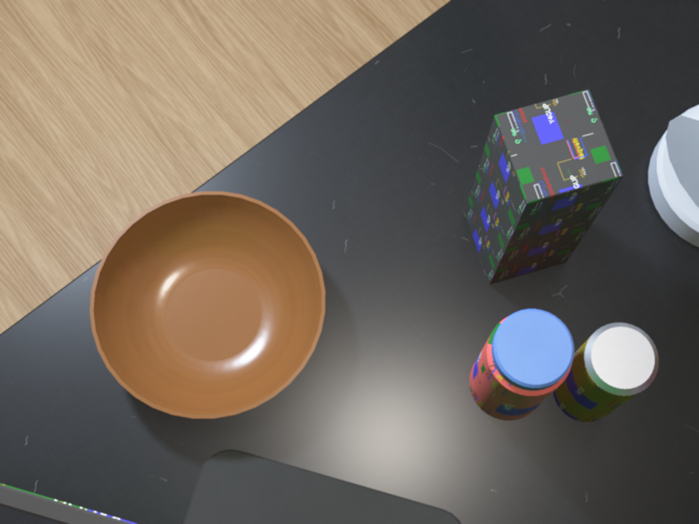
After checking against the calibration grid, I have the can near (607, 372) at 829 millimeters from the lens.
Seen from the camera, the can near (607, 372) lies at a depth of 829 millimeters.
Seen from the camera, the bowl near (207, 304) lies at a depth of 986 millimeters.
